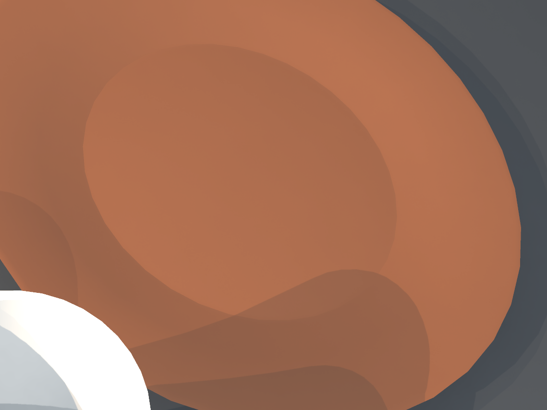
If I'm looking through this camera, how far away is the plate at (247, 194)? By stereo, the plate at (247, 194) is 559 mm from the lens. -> 559 mm
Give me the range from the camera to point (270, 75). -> 613 mm
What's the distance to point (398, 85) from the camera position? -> 632 mm
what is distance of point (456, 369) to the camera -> 517 mm
